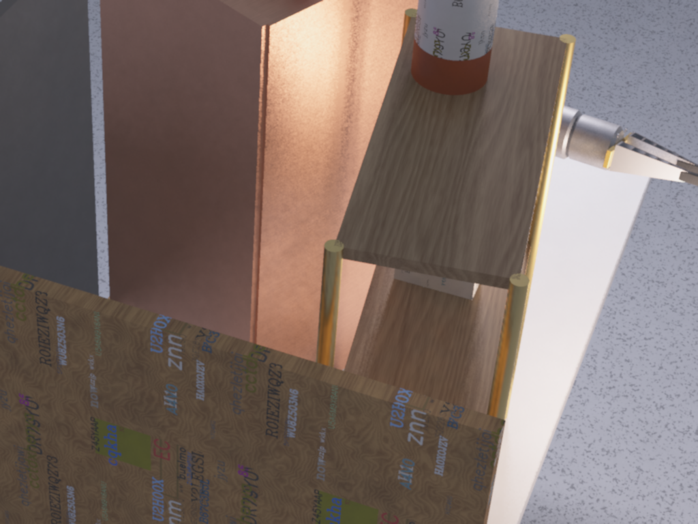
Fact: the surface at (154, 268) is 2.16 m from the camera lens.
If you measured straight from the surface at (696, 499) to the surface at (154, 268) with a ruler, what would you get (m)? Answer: 1.39 m
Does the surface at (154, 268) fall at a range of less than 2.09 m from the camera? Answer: no
